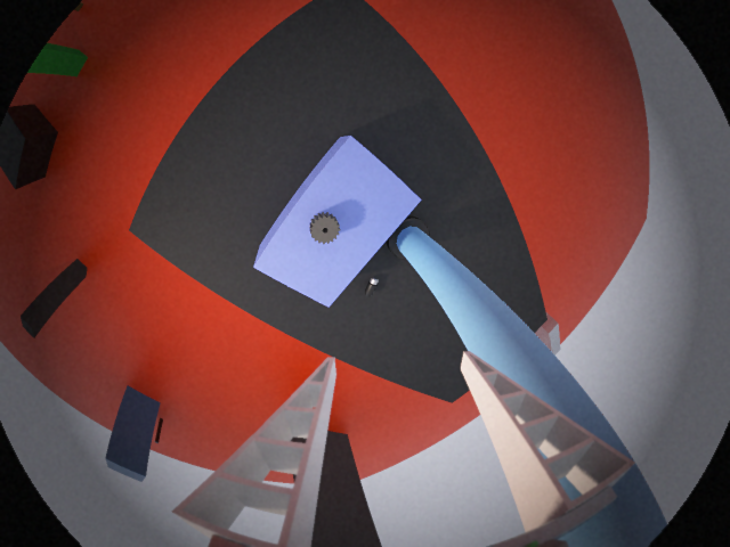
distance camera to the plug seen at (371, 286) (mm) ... 510
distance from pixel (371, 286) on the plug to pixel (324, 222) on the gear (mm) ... 222
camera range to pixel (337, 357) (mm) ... 622
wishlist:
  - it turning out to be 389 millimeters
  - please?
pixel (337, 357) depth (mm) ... 622
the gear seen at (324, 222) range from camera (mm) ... 321
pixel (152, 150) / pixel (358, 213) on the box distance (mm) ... 1164
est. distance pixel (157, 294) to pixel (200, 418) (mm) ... 1540
